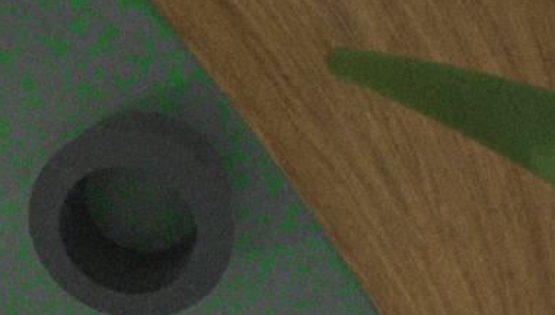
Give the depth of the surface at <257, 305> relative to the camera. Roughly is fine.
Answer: 28 cm
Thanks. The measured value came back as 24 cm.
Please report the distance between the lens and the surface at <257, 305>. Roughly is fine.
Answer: 24 cm
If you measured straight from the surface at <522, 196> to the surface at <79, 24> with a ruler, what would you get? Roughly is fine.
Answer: 135 cm
